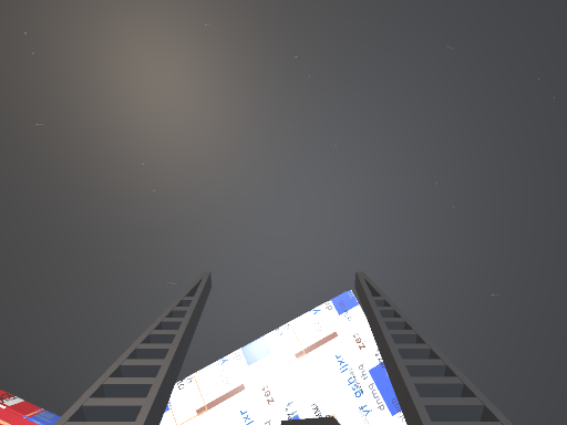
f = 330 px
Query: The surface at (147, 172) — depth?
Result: The distance between the lens and the surface at (147, 172) is 31.8 cm.
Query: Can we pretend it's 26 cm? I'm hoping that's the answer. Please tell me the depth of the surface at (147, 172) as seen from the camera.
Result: The camera sees the surface at (147, 172) at a depth of 31.8 cm.
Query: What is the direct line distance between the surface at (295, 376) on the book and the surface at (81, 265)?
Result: The vector from the surface at (295, 376) on the book to the surface at (81, 265) has a length of 20.6 cm.
